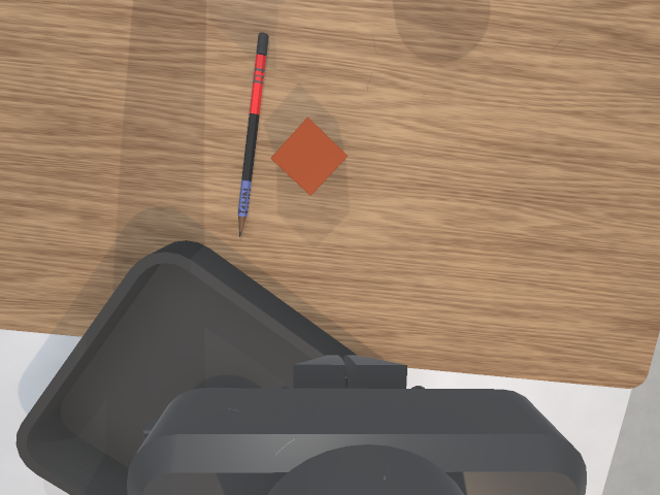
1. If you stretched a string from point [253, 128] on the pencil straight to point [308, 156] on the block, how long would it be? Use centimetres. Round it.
6
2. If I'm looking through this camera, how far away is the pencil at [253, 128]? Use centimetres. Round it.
32
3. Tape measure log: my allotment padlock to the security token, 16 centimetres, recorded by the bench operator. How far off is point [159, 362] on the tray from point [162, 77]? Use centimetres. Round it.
23
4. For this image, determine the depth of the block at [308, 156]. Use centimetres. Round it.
29
